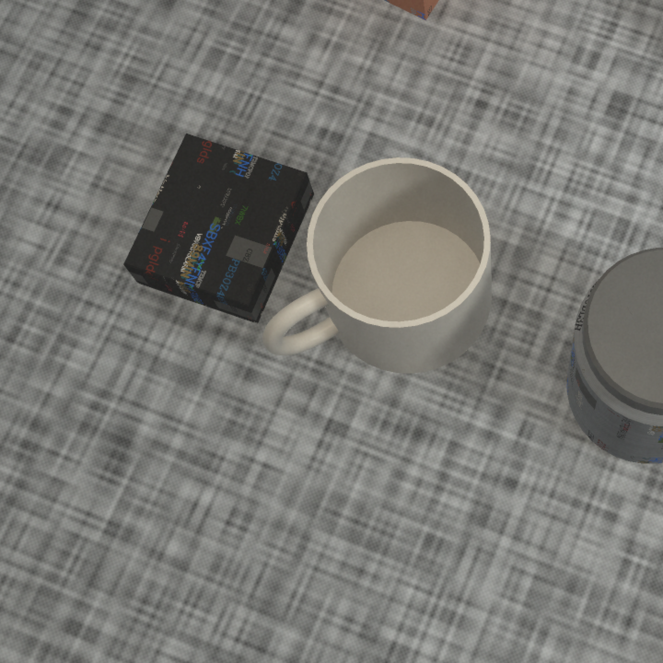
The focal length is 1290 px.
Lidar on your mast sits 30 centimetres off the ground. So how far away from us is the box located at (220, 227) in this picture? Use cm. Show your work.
Real span ~ 7.6 cm
Endpoints: (155, 198), (286, 256)
Span in the image = sqrt((286 - 155)**2 + (256 - 198)**2) = 143 px
Depth = focal length * real span / span in the image = 1290 * 7.6 / 143 = 68.6 cm
